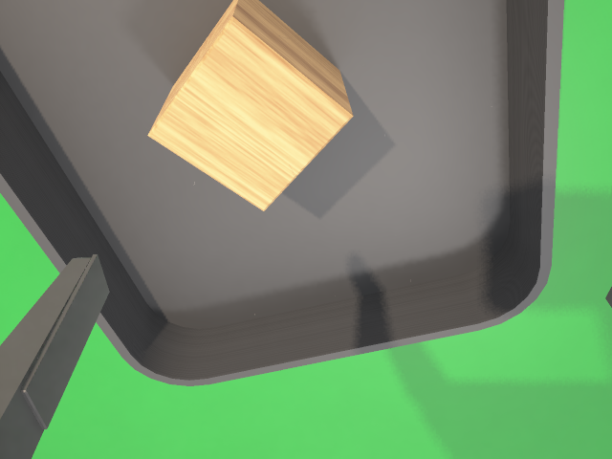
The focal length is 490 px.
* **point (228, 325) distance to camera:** 10 inches
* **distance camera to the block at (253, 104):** 6 inches
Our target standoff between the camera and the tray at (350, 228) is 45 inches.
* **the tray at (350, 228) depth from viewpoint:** 9 inches
